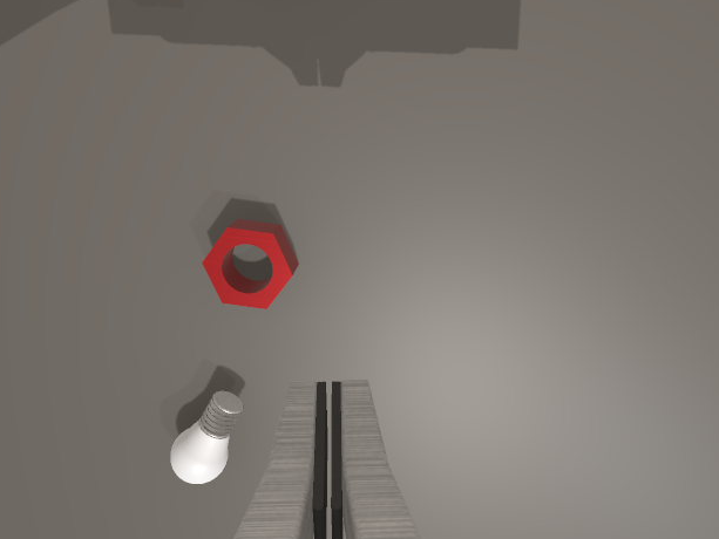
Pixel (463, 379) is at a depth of 22 cm.
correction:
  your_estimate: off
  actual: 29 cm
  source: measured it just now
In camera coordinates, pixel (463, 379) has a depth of 29 cm.
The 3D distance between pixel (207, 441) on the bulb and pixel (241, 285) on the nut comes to 8 cm.
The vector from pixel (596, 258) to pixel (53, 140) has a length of 25 cm.
